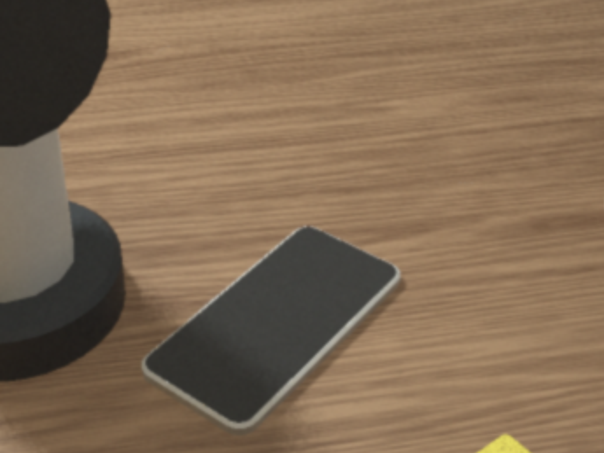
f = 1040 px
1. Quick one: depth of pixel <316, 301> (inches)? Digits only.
22.4
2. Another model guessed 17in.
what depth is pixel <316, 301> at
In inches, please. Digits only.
22.4
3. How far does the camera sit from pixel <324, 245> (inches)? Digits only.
23.9
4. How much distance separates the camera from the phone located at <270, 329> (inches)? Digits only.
21.7
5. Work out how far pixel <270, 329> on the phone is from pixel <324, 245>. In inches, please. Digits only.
3
